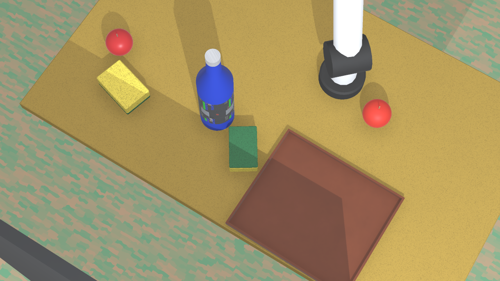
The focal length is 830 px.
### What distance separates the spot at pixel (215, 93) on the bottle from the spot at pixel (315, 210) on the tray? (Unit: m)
Around 0.34 m.

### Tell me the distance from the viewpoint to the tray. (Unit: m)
It's roughly 1.78 m from the lens.

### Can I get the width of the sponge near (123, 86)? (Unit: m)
The sponge near (123, 86): about 0.07 m.

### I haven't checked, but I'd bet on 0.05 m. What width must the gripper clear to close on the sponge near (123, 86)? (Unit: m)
Something like 0.07 m.

